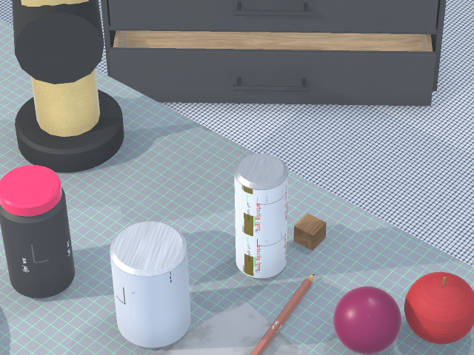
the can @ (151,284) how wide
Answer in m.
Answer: about 0.07 meters
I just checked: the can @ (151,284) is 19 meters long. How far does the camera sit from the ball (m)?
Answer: about 1.34 meters
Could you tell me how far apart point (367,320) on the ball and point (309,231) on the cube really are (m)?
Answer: about 0.17 meters
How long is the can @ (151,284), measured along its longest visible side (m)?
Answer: That 19 meters doesn't fit this picture. I'd estimate 0.13 meters.
